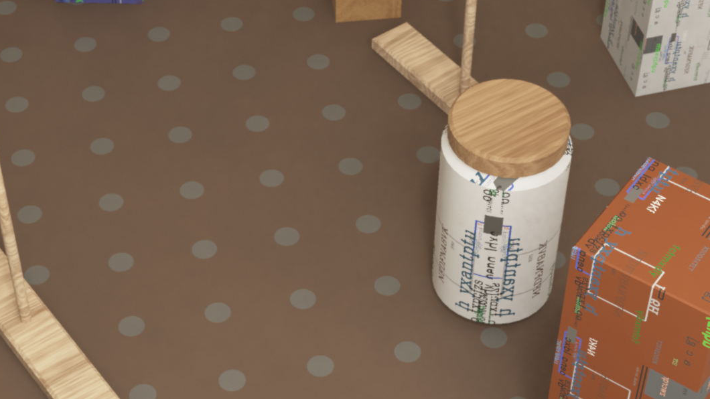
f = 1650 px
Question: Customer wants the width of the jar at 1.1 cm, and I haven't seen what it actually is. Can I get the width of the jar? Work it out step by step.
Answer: Depth ≈ 91.3 cm
Edge pixels: (438, 191), (562, 210)
Size in the image = √((562 - 438)² + (210 - 191)²) = 125 px
True size = depth × size in the image / focal length = 91.3 × 125 / 1650 = 6.9 cm
